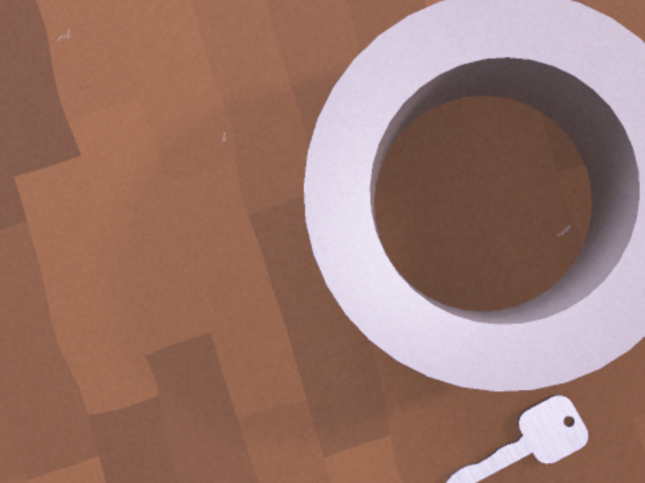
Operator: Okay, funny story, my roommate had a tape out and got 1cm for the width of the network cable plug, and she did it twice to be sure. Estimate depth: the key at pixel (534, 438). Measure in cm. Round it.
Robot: 24
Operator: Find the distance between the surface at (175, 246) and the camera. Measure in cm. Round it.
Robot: 26
